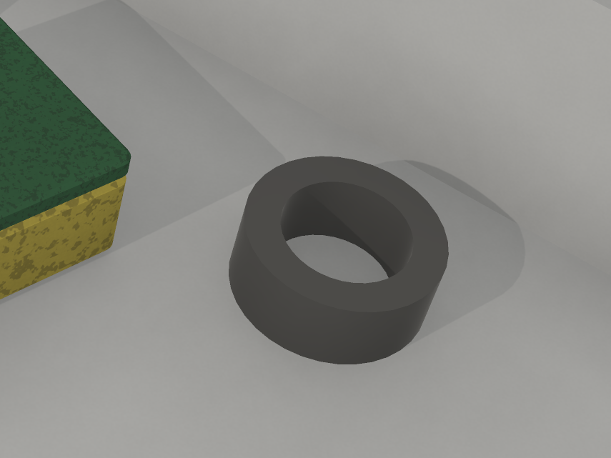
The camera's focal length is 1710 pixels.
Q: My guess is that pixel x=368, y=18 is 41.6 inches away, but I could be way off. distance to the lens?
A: Roughly 16.8 inches.
